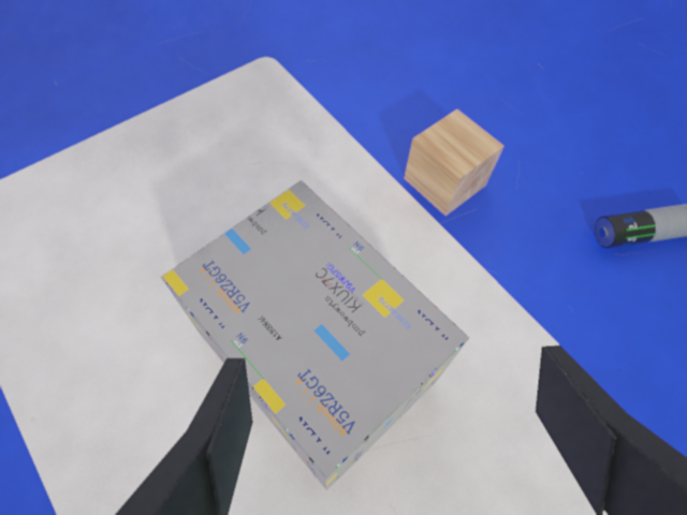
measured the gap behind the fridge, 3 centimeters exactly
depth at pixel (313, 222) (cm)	23
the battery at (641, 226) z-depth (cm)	31
